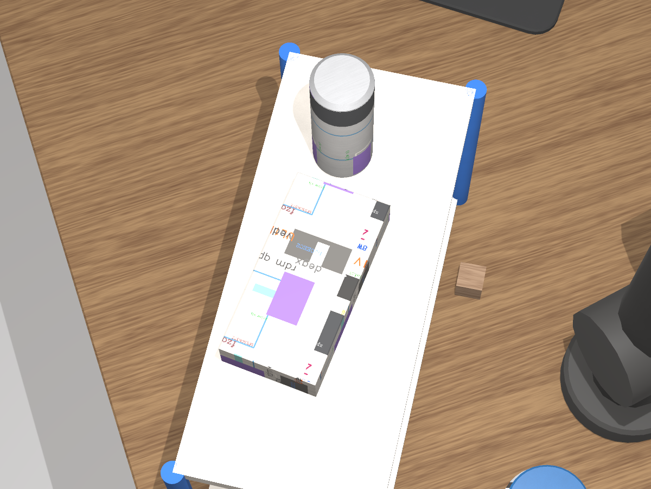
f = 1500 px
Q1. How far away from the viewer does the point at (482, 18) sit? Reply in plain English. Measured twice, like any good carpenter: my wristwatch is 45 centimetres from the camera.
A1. Roughly 165 centimetres from the viewpoint.

